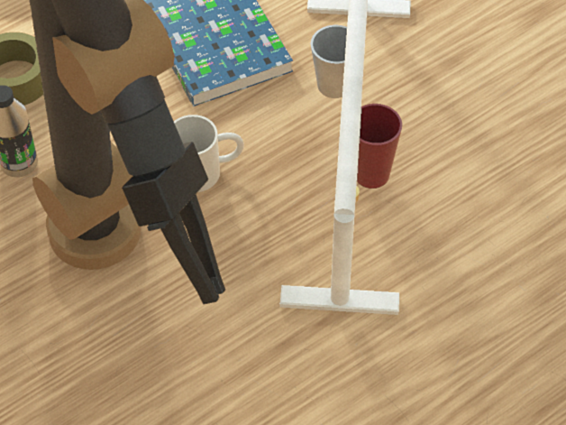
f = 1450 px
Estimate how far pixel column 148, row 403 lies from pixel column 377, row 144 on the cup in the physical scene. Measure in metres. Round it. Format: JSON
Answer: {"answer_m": 0.5}
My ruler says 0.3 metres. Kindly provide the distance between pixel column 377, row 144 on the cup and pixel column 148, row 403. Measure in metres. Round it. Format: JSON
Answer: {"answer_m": 0.3}
